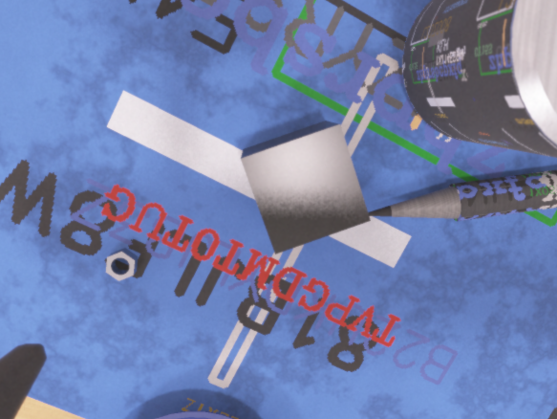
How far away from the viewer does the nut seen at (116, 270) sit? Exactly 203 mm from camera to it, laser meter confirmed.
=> 203 mm
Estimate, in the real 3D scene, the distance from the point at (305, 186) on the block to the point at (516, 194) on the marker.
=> Approx. 88 mm
